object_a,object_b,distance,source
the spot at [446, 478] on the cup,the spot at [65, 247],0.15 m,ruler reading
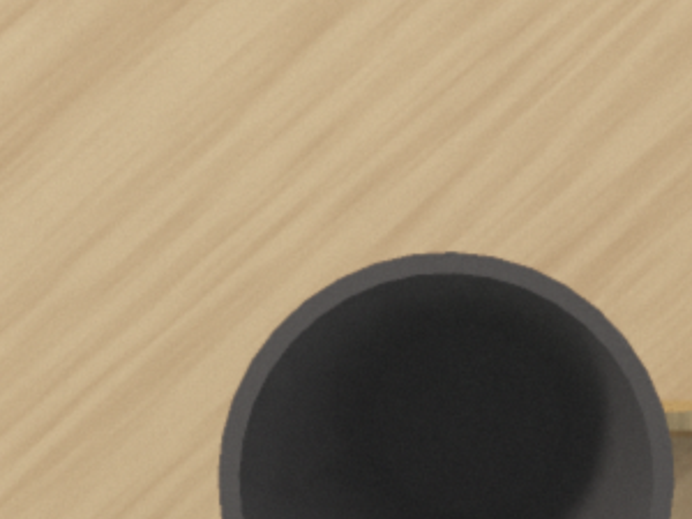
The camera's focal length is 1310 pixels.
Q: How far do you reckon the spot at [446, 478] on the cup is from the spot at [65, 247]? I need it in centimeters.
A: According to the information above, 15 cm.
